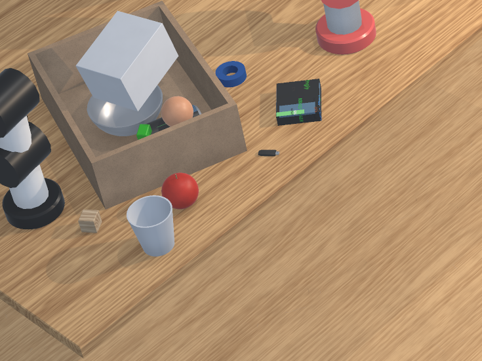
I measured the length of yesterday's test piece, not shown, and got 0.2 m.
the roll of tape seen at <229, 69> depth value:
3.67 m
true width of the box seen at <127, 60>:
0.15 m
